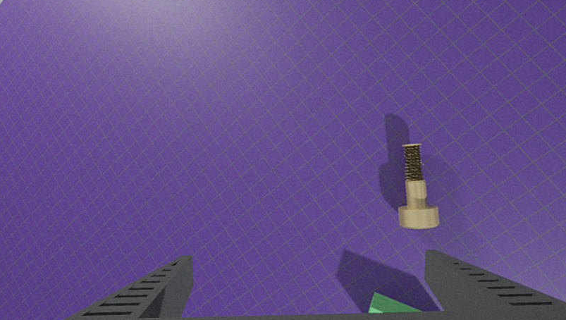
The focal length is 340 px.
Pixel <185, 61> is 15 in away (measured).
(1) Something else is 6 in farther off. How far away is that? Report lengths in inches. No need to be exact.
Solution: 21 in
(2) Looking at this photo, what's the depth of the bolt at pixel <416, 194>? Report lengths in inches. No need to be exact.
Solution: Around 11 in
